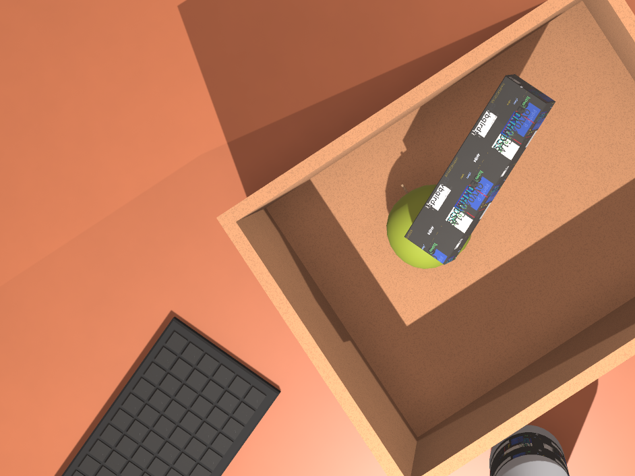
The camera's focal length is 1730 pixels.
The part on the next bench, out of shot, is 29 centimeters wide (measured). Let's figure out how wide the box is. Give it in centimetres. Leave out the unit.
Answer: 5
